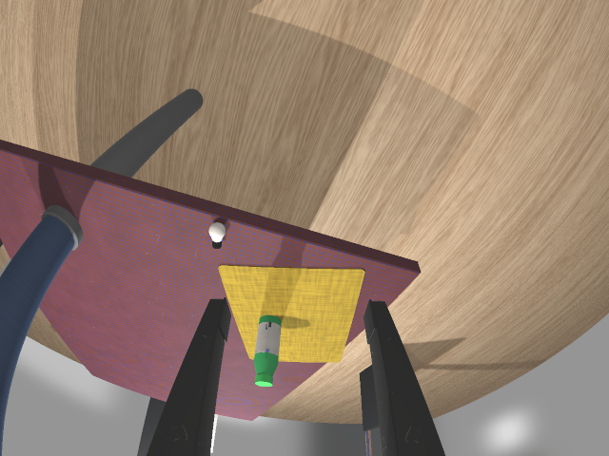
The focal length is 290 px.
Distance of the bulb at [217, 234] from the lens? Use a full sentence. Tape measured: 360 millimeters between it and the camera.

The z-distance from the camera to the bulb at [217, 234] is 360 millimeters.

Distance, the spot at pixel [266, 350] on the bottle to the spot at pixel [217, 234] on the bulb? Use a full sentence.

In the real scene, the spot at pixel [266, 350] on the bottle and the spot at pixel [217, 234] on the bulb are separated by 232 millimeters, point to point.

